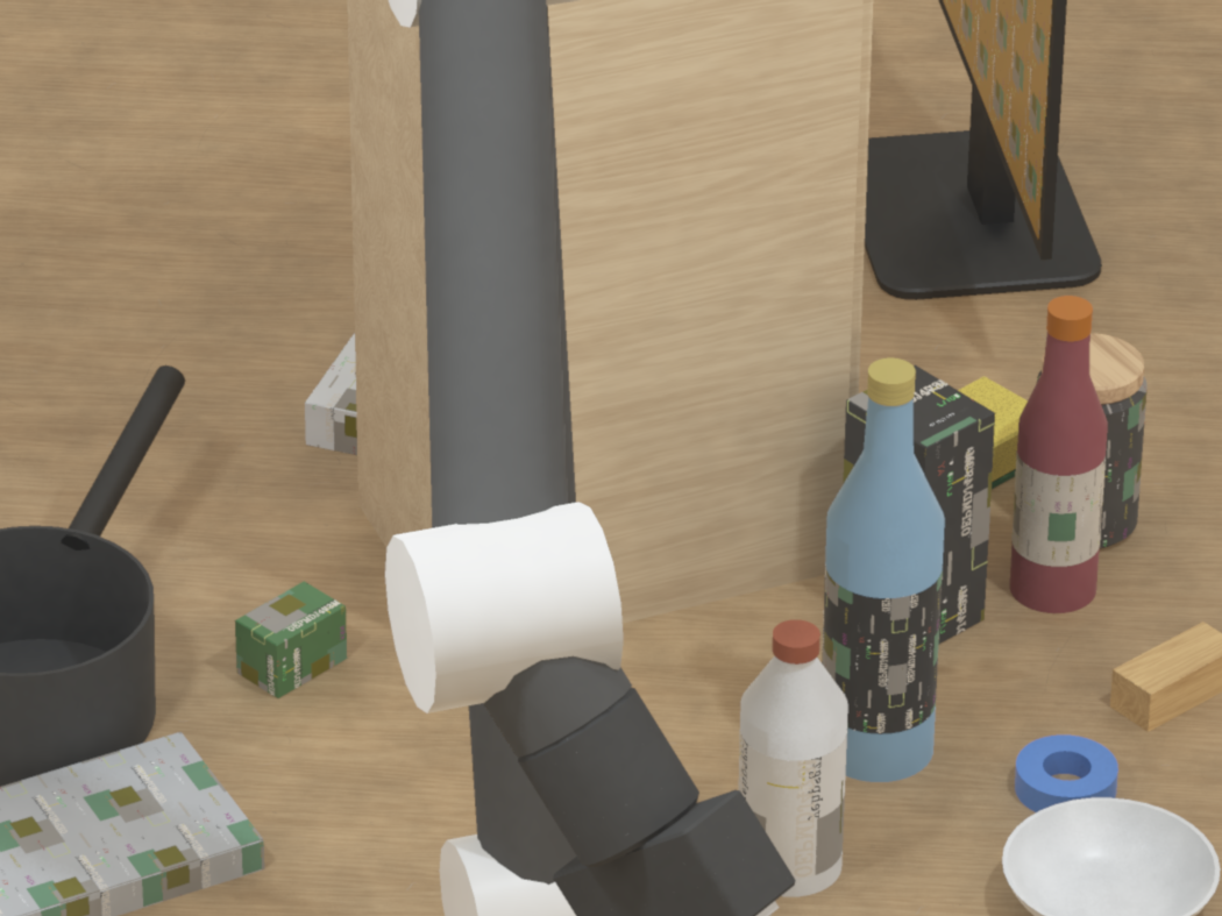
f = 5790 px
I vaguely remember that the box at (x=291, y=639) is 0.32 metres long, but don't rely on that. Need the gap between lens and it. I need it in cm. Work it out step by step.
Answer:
Real size: about 8.4 cm
Edges: (237, 670), (345, 608)
Size in pixels = sqrt((345 - 237)^2 + (670 - 608)^2) = 125 px
Depth = focal length * real size / size in pixels = 5790 * 8.4 / 125 = 389.1 cm
